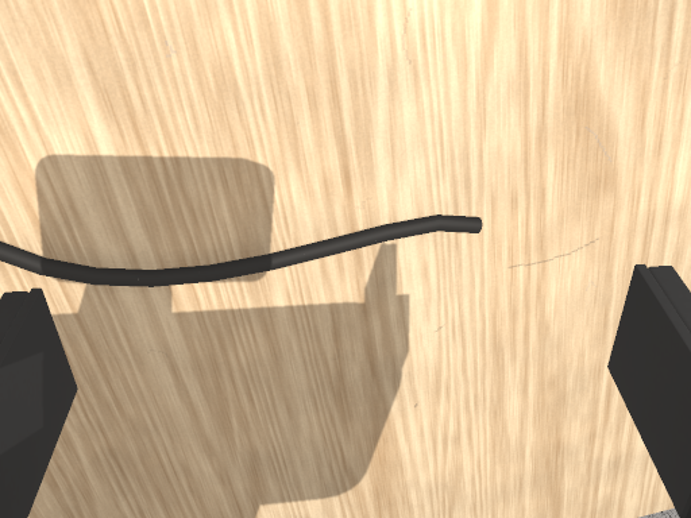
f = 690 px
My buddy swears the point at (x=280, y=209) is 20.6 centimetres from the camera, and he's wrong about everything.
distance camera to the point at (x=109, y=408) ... 24.5 centimetres
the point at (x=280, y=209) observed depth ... 21.5 centimetres
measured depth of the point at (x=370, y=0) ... 18.6 centimetres
